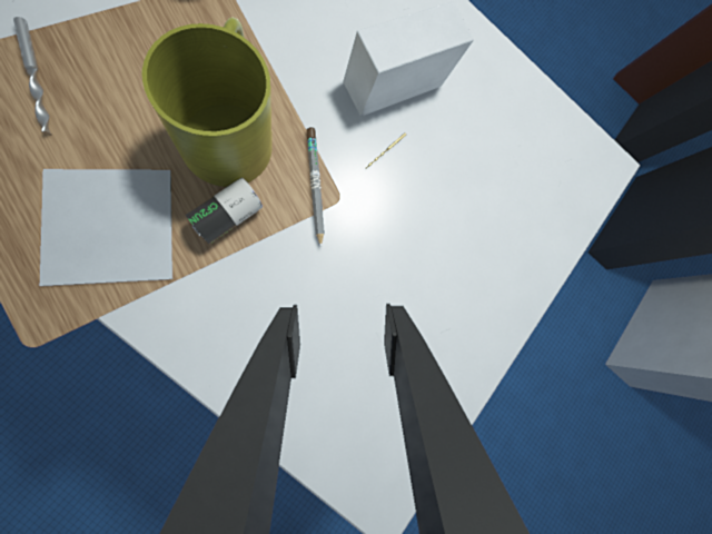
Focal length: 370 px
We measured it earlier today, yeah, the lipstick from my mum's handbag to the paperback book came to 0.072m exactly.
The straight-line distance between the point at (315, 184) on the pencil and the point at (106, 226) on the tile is 0.195m.
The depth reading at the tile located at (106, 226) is 0.334m.
